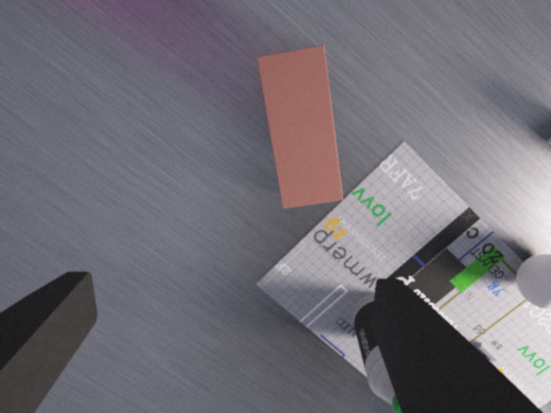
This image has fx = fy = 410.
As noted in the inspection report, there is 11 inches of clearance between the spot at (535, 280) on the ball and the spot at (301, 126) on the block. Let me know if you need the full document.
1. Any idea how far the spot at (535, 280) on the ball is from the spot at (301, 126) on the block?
That's given as 11 inches.
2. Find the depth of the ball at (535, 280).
15.8 inches.
